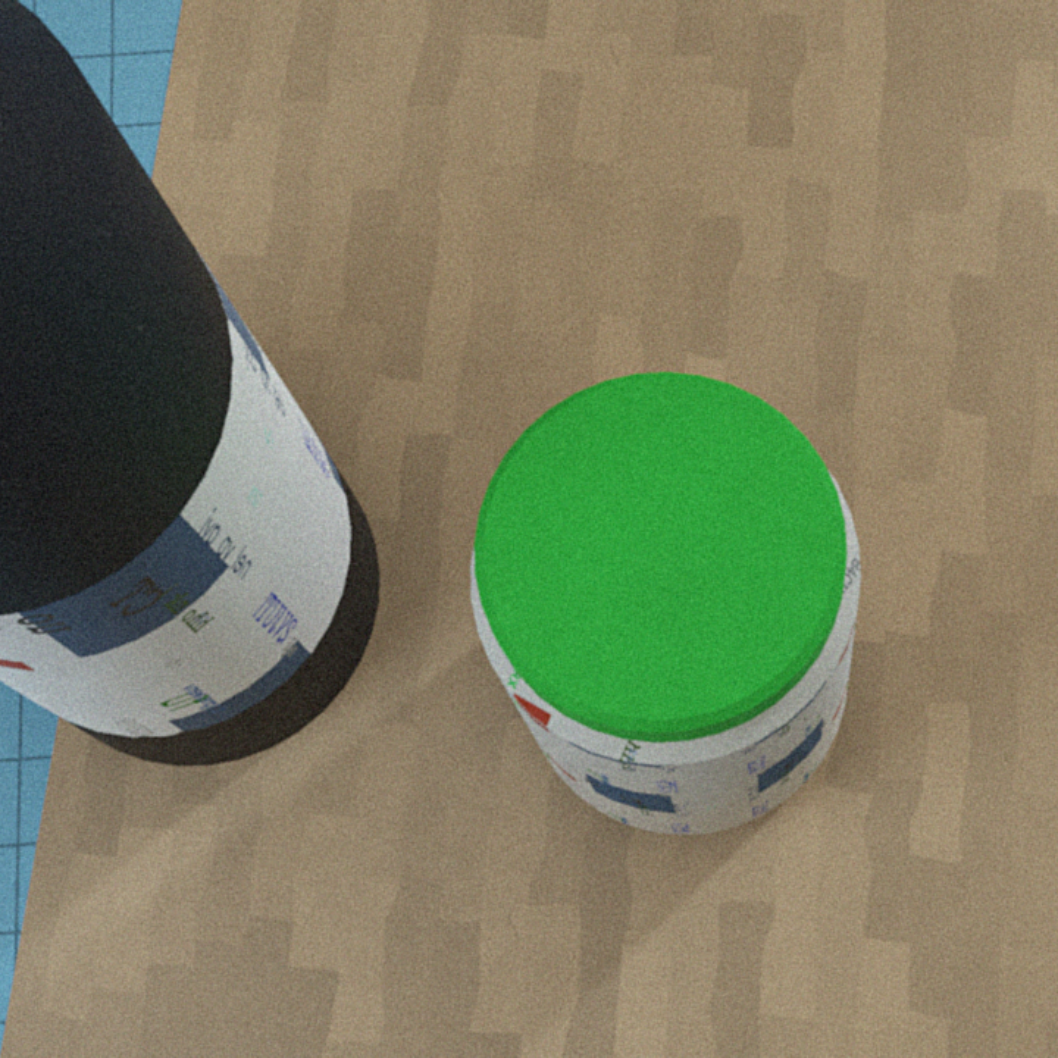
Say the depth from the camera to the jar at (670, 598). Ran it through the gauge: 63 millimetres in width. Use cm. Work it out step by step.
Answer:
Physical size ≈ 6.3 cm (your figure)
Edges: (470, 577), (854, 625)
Apparent size = √((854 − 470)² + (625 − 577)²) = 387 px
Focal length ≈ 2270 px
Depth = focal length × physical size / apparent size = 2270 × 6.3 / 387 = 37.0 cm
